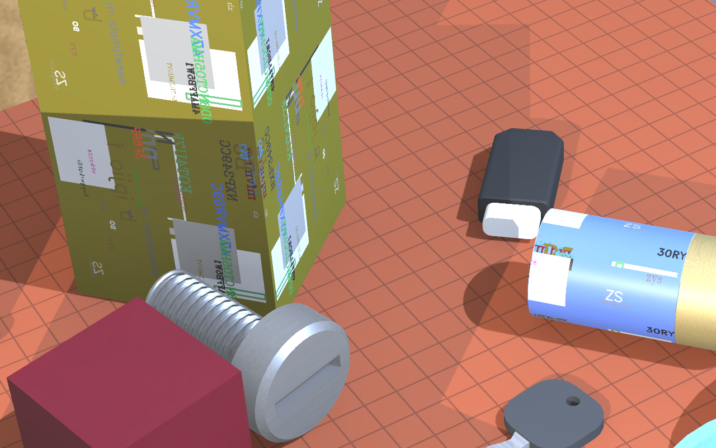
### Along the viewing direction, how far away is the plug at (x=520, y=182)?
approximately 23.8 inches

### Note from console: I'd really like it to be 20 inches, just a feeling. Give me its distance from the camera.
approximately 23.8 inches

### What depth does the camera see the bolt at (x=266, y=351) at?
approximately 20.2 inches

